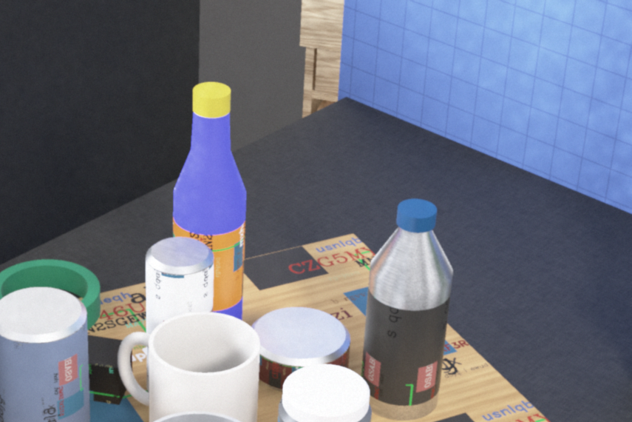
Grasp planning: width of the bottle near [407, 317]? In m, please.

0.06 m

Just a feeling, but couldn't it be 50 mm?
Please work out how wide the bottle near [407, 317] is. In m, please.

0.06 m

